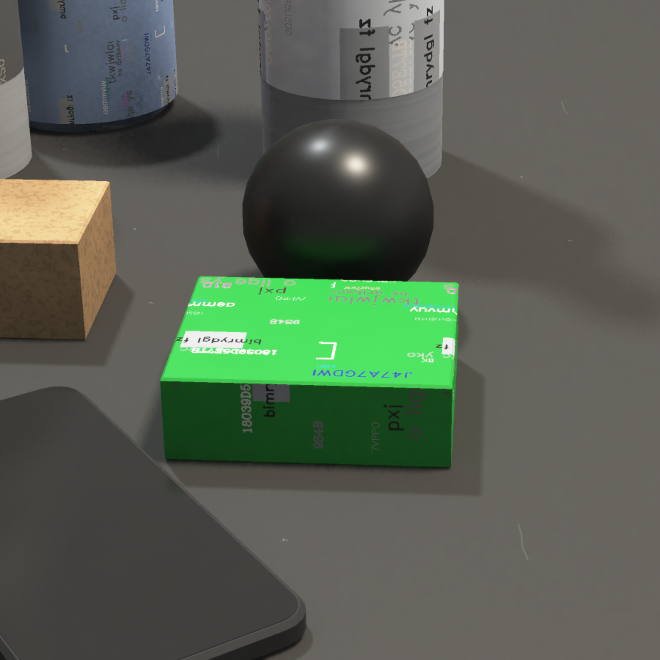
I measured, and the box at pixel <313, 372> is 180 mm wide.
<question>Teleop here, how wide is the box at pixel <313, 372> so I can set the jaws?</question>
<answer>180 mm, going by the figure you gave.</answer>
